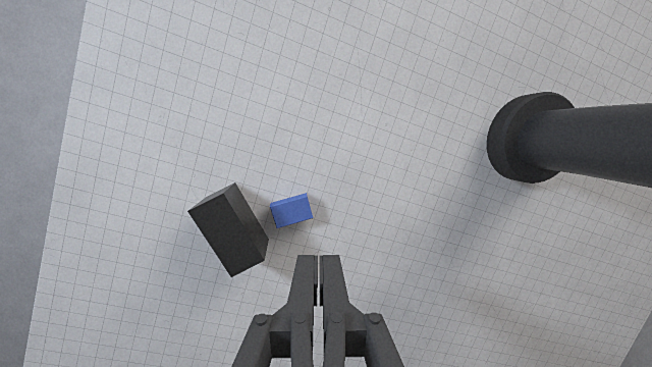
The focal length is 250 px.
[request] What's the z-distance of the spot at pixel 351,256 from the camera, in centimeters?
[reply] 26.8
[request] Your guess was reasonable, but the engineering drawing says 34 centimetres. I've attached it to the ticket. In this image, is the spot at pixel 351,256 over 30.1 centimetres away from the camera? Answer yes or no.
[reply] Yes
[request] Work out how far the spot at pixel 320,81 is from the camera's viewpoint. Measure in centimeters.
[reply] 29.2
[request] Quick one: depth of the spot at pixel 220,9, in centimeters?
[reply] 26.5
